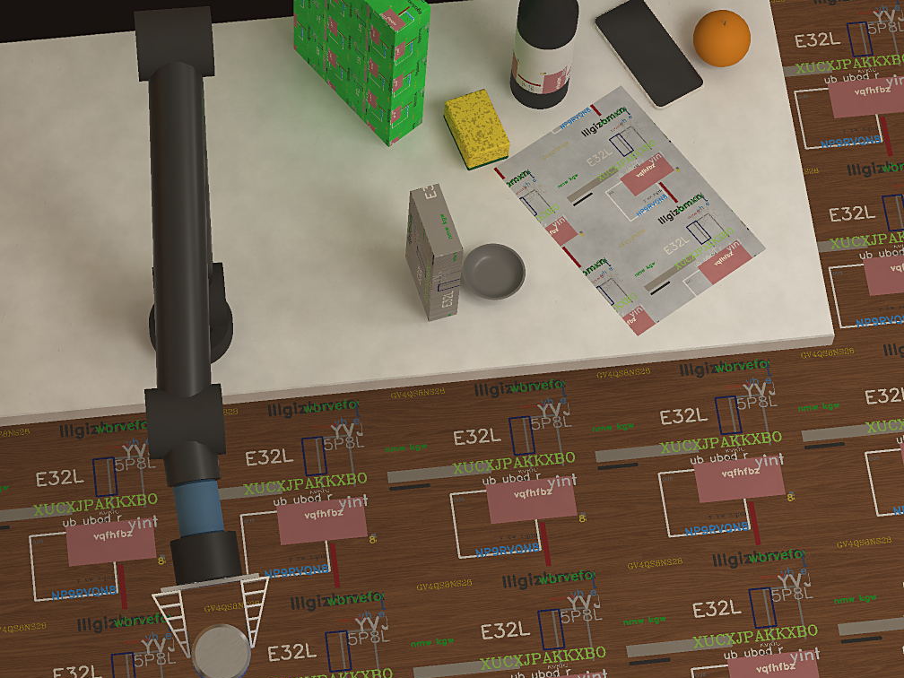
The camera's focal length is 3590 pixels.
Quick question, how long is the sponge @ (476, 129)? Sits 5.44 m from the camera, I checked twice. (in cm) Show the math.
Distance from the camera ≈ 544.0 cm (given)
Opposite edges: (461, 96), (491, 162)
Size in pixels = √((491 − 461)² + (162 − 96)²) = 72 px
True size = distance from the camera × size in pixels / focal length = 544.0 × 72 / 3590 = 10.9 cm
